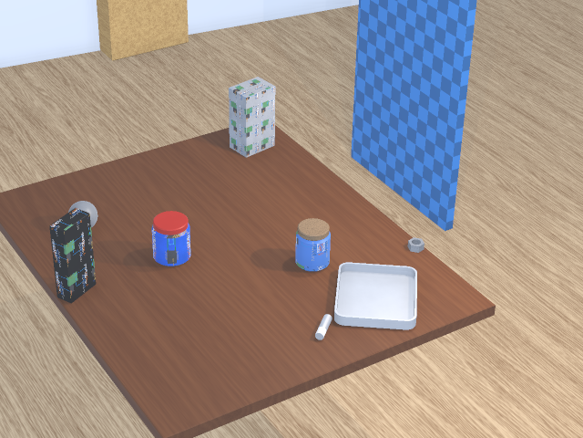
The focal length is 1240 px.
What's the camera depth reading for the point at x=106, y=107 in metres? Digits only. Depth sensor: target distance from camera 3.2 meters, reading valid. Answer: 3.2
